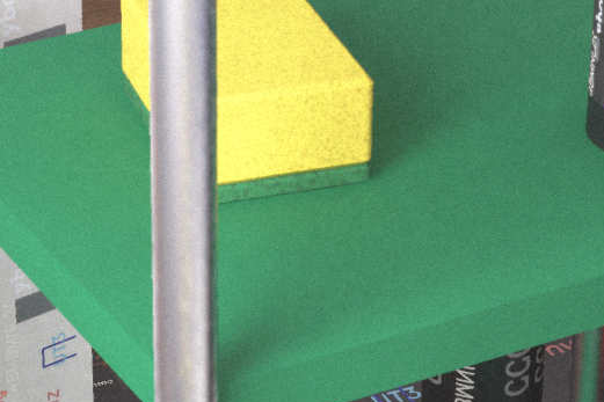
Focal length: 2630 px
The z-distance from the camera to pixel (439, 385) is 1141 mm.
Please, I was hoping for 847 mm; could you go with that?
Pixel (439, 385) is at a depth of 1141 mm.
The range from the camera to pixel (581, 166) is 823 mm.
